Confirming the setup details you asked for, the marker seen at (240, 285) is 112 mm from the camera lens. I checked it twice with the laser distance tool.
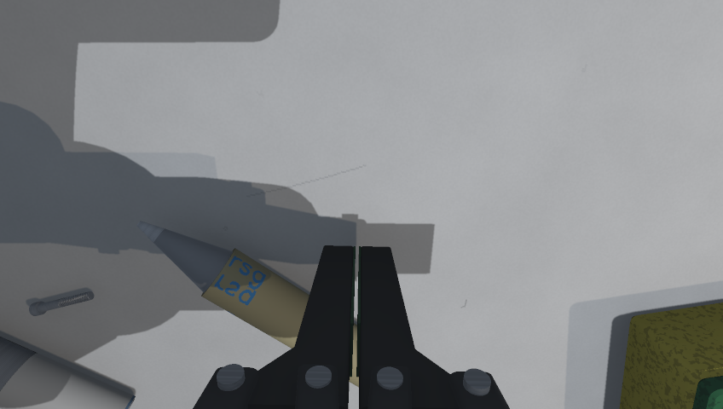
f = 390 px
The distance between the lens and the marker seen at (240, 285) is 112 mm.
